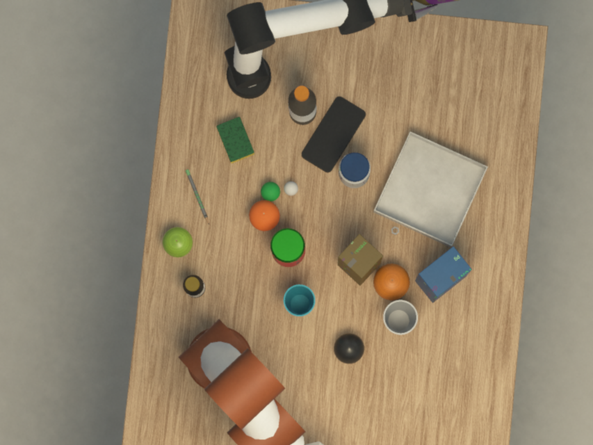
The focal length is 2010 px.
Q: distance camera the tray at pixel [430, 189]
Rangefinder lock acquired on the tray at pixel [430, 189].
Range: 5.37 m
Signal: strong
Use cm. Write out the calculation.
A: Distance from the camera: about 537.0 cm (your figure)
There's nothing to calculate: the depth is 537.0 cm.
